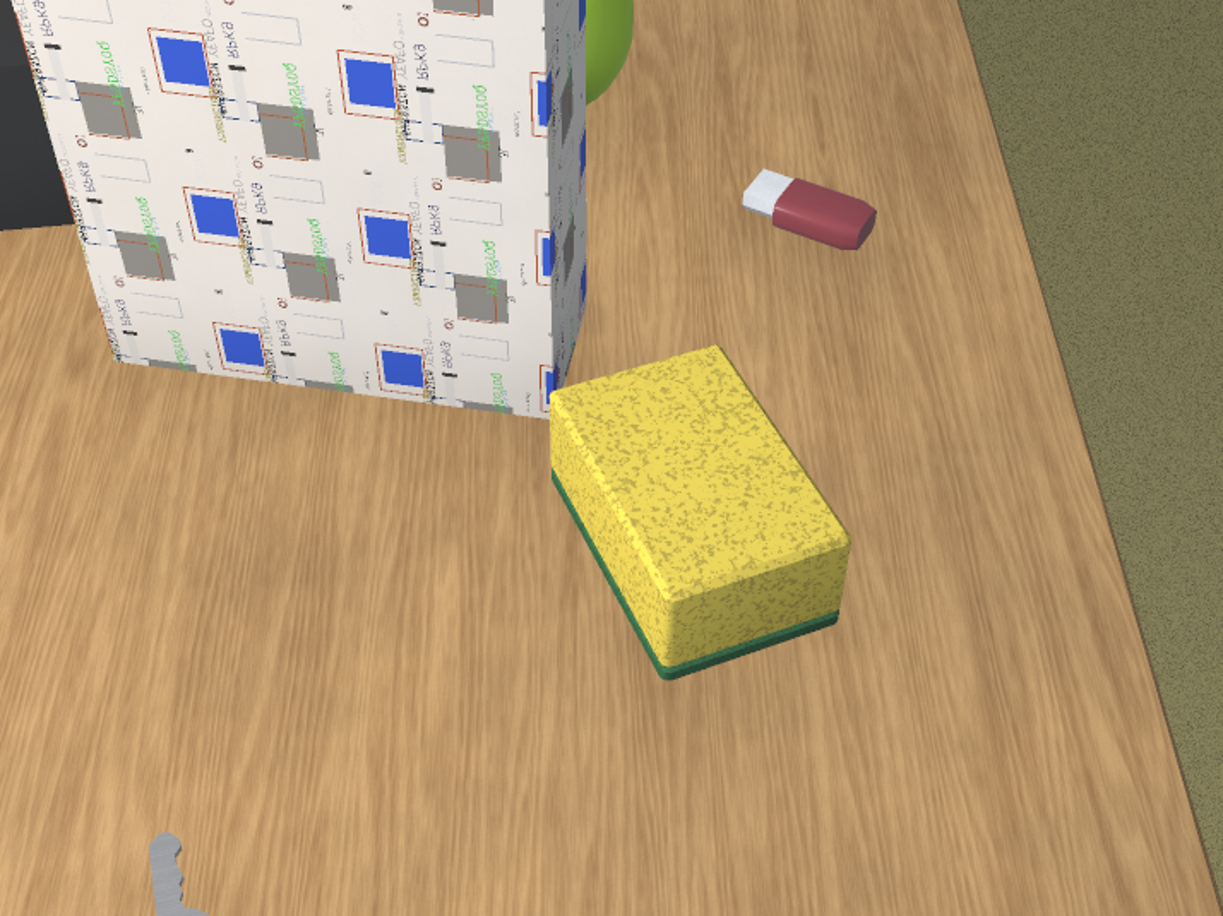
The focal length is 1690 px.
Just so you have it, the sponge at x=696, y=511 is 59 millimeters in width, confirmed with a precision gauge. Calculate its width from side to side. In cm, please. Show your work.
Physical size ≈ 5.9 cm, as given
No estimate is needed, so the answer is 5.9 cm.
